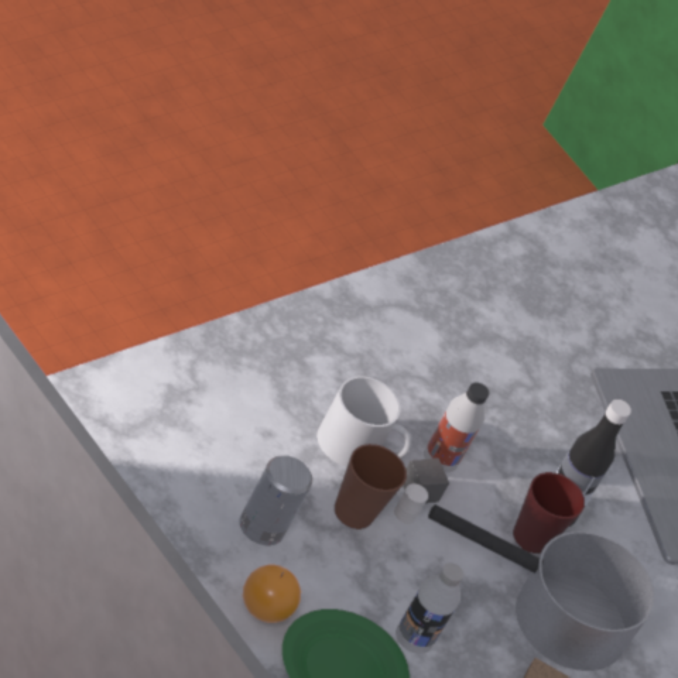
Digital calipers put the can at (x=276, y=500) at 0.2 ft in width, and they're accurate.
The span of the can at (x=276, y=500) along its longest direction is 0.4 ft.
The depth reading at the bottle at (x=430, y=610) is 15.5 ft.
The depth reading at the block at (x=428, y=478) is 16.2 ft.
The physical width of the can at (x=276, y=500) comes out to 0.2 ft.
